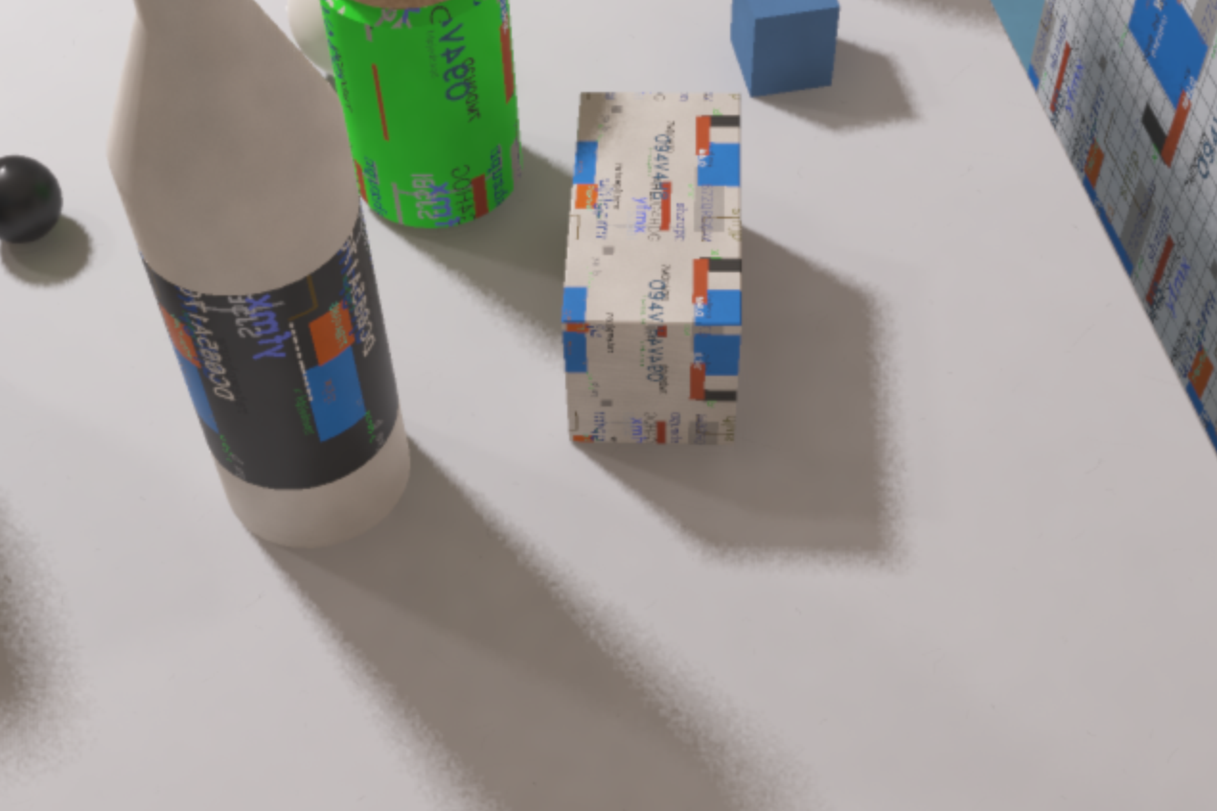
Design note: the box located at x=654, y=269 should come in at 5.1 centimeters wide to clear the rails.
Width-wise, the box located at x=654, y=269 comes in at 6.6 centimeters.
